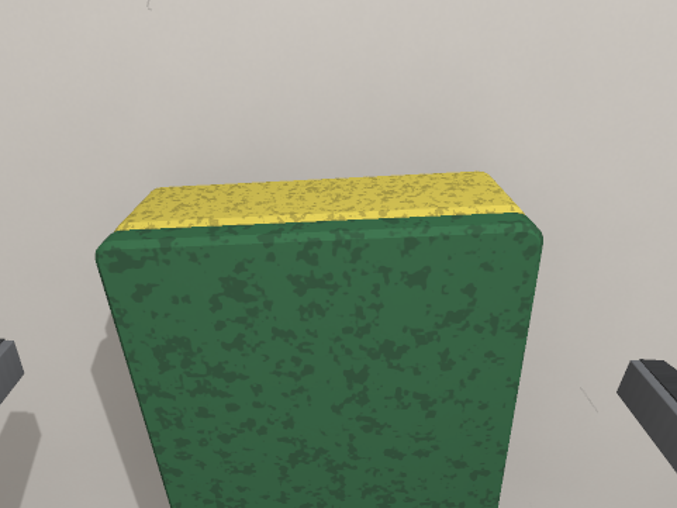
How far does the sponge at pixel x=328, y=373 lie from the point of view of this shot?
83 millimetres

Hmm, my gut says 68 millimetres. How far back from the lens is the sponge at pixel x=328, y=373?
83 millimetres

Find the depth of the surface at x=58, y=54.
84 millimetres

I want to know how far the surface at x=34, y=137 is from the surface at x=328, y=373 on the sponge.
72 millimetres

